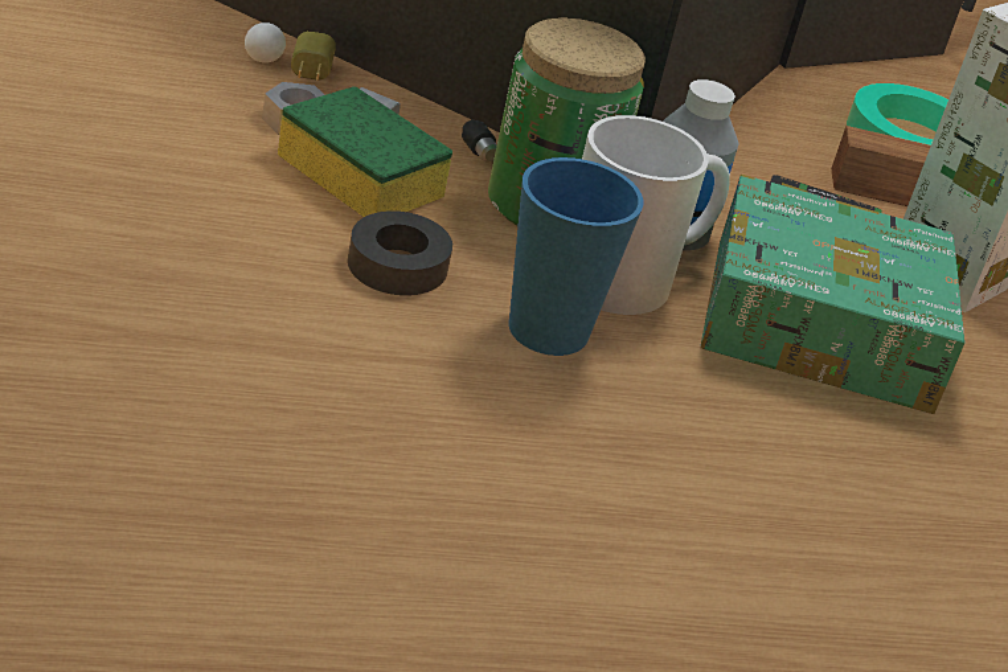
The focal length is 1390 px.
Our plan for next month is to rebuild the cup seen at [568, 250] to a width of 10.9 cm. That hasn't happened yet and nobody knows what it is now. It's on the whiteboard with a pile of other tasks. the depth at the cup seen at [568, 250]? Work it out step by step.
True size: about 5.8 cm
Endpoints: (516, 252), (619, 262)
Apparent size = sqrt((619 - 516)^2 + (262 - 252)^2) = 103 px
Distance from the camera = focal length * true size / apparent size = 1390 * 5.8 / 103 = 78.3 cm
